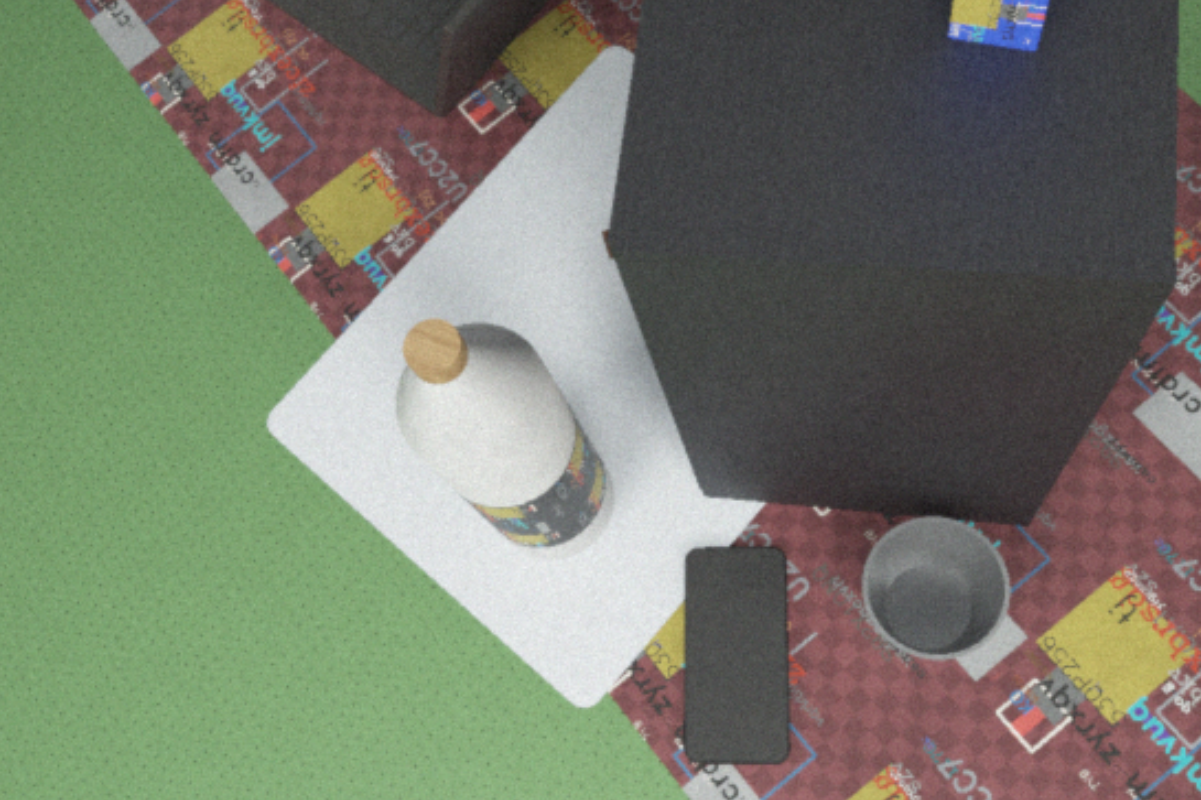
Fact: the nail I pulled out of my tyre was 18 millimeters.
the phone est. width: 70 millimeters
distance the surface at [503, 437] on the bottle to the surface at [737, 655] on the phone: 275 millimeters
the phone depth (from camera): 895 millimeters
